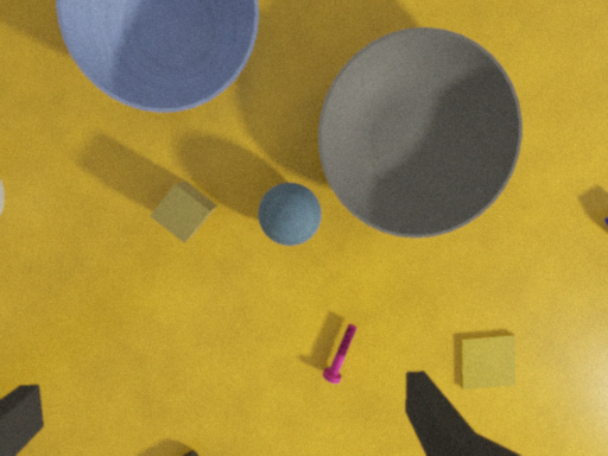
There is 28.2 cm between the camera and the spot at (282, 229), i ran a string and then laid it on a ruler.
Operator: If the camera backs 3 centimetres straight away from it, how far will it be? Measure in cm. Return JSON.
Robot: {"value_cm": 31.2}
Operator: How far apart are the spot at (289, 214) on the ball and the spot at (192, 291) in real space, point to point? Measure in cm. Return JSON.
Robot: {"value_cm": 10.6}
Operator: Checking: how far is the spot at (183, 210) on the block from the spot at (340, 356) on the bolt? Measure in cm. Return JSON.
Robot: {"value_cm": 15.8}
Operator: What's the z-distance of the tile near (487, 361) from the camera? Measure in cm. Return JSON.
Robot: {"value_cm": 34.3}
